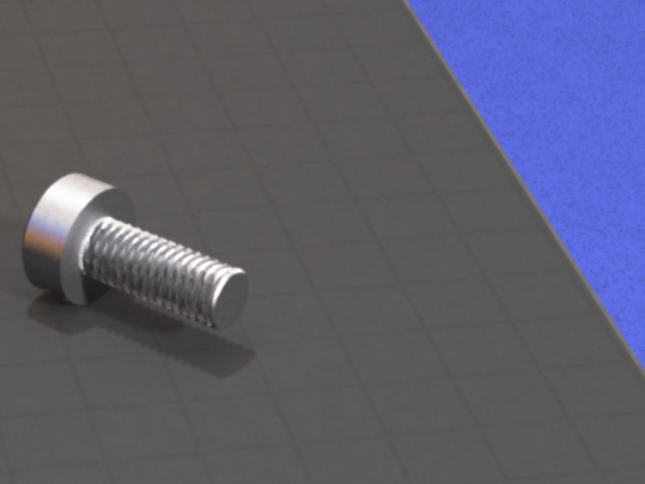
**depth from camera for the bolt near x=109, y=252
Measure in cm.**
38

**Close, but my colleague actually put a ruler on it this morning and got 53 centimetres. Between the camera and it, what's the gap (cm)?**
53

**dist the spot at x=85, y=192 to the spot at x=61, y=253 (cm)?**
1

